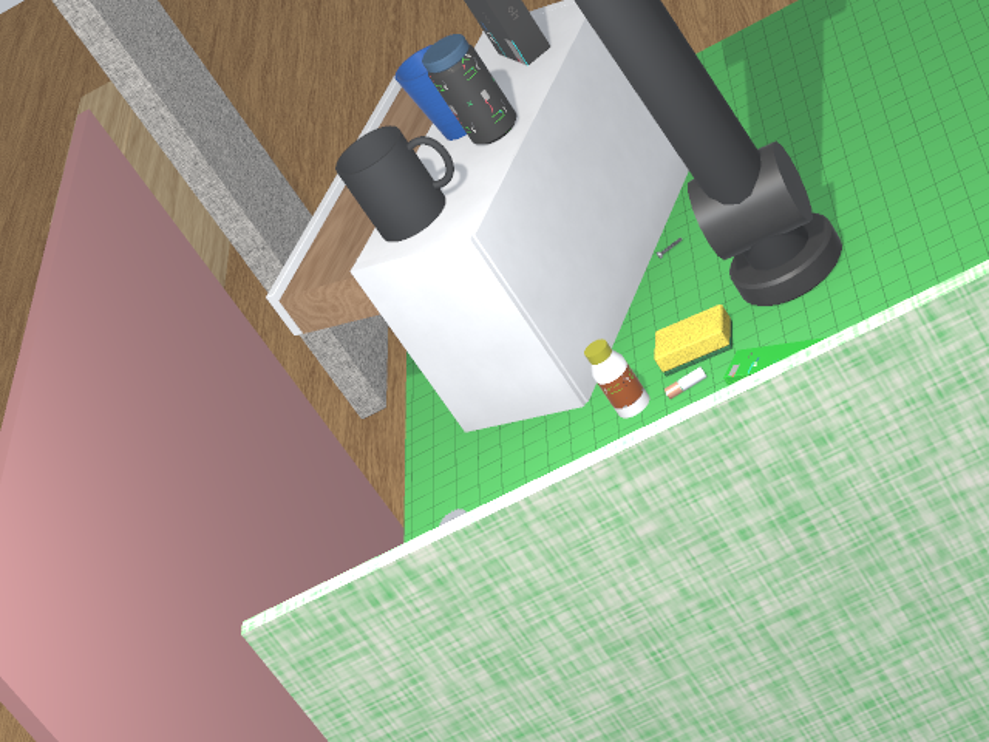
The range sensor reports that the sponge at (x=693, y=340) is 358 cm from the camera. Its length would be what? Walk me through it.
Depth = 358.0 cm (from the question)
Endpoints: (656, 355), (731, 324)
Span in pixels = √((731 - 656)² + (355 - 324)²) = 81 px
Focal length ≈ 2630 px
Real span = depth · span in pixels / focal length = 358.0 · 81 / 2630 = 11.0 cm
